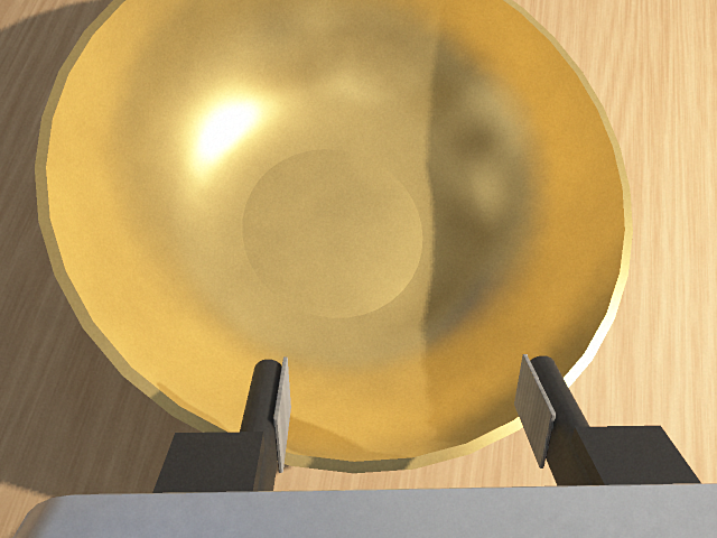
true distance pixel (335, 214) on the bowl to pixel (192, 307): 0.073 m.
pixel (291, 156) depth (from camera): 0.242 m.
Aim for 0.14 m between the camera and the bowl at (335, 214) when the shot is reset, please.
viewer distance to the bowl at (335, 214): 0.237 m.
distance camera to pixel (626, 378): 0.242 m.
